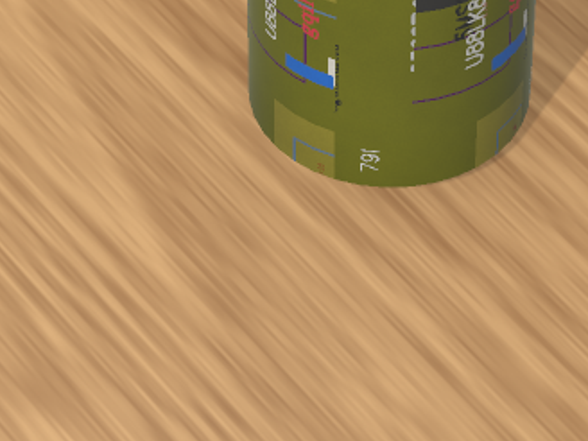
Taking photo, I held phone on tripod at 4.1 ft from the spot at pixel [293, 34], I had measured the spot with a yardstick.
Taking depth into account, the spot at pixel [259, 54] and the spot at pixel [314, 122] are 0.1 ft apart.
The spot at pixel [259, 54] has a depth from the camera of 4.2 ft.
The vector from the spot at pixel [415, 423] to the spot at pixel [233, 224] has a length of 0.3 ft.
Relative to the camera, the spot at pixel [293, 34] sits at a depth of 4.1 ft.
